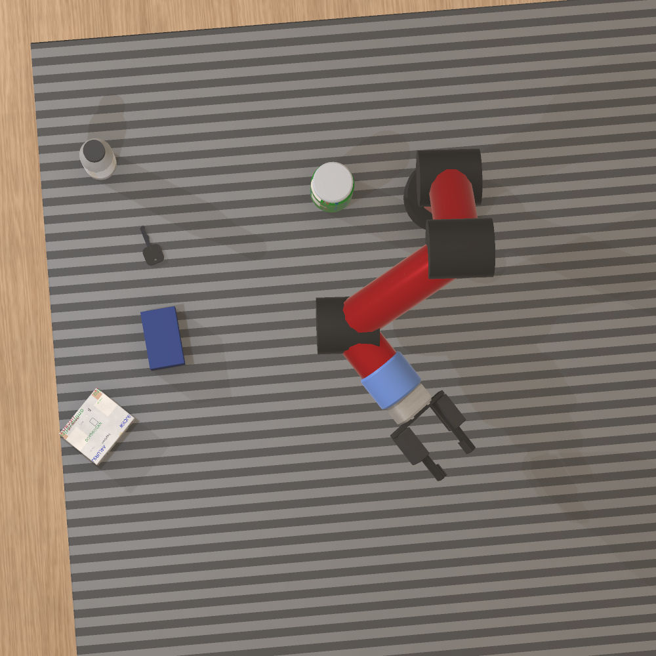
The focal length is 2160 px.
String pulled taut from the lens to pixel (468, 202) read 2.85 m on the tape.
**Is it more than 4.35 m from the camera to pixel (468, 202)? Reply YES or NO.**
NO

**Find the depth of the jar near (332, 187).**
3.03 m

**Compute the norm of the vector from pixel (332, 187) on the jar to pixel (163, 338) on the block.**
0.32 m

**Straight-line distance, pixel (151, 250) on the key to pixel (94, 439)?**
0.28 m

